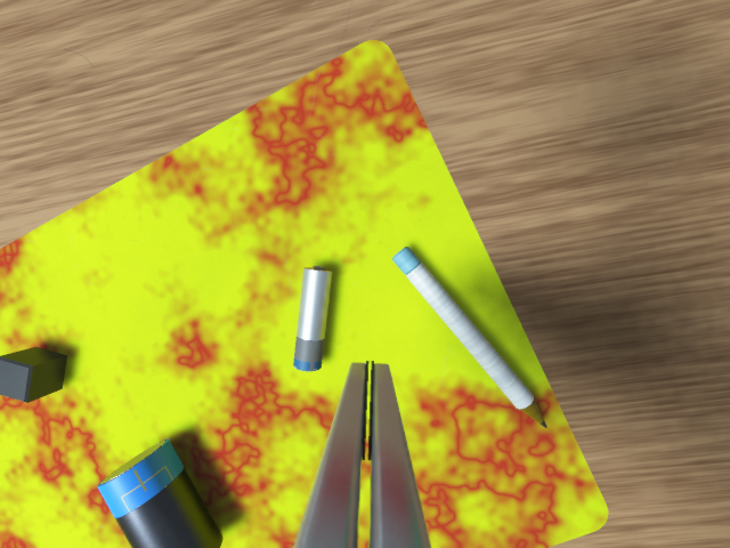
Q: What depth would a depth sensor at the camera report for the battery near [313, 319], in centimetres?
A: Approximately 16.2 cm.
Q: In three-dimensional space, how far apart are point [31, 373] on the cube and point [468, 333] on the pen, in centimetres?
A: 22.2 cm
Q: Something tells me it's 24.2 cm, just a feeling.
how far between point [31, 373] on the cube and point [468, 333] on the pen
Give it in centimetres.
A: 22.2 cm or so.
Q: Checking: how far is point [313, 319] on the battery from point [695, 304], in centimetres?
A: About 18 cm.
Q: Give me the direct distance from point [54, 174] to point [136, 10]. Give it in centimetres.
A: Close to 9.8 cm.
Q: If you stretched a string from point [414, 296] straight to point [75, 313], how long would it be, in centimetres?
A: It's about 19 cm.
